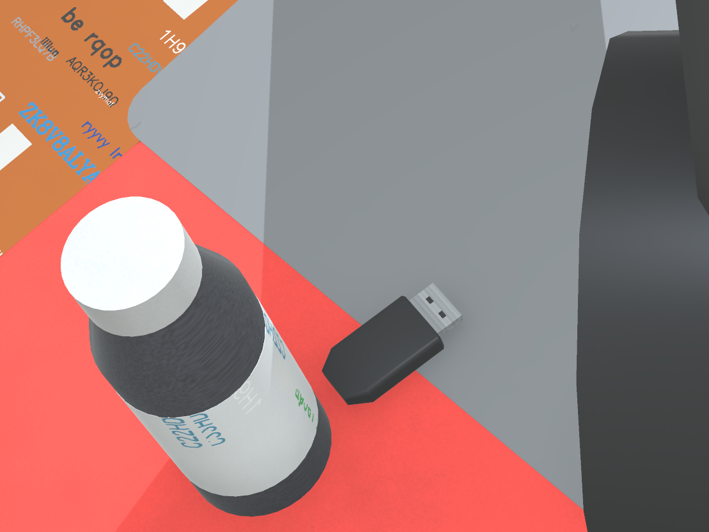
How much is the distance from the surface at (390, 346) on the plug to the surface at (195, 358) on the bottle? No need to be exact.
Around 0.09 metres, point to point.
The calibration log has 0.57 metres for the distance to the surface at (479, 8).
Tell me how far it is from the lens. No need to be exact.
0.57 metres from the camera.
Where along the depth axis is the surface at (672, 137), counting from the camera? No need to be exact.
The camera is 0.3 metres from the surface at (672, 137).
